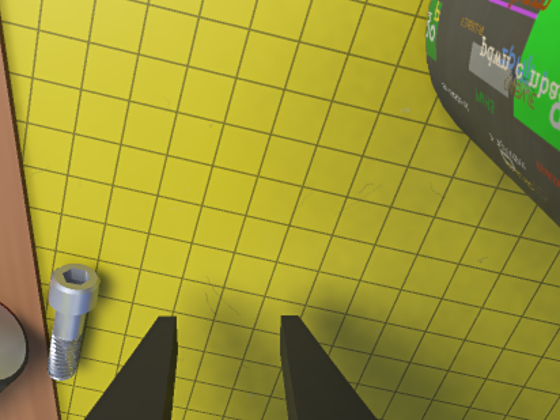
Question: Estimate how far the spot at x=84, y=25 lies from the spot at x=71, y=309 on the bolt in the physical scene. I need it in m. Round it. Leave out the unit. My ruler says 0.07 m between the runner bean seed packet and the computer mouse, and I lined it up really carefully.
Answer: 0.07

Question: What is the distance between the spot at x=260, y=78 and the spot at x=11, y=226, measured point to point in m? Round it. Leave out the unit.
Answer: 0.07

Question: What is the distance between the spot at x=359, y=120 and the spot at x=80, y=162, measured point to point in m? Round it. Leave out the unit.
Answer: 0.07

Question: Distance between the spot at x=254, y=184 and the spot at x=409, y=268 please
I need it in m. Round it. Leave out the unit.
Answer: 0.05

